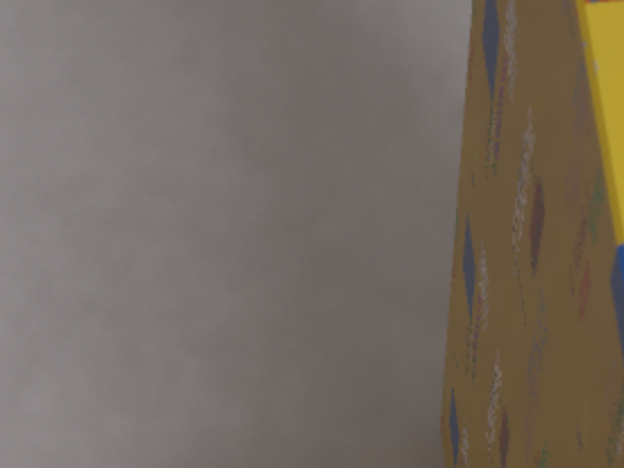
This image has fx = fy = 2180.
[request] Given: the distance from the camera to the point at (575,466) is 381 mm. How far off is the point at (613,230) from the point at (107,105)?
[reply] 471 mm
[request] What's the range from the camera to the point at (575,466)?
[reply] The depth is 381 mm.
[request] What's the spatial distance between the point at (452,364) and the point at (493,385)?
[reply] I get 118 mm.
